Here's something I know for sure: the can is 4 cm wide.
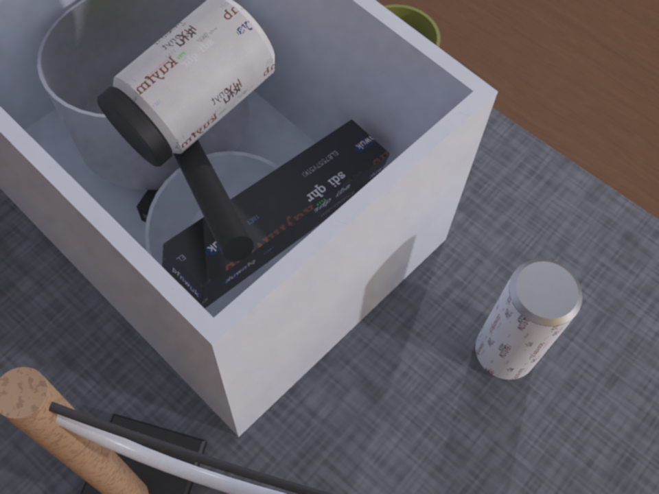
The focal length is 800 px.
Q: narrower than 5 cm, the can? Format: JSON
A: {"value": true}
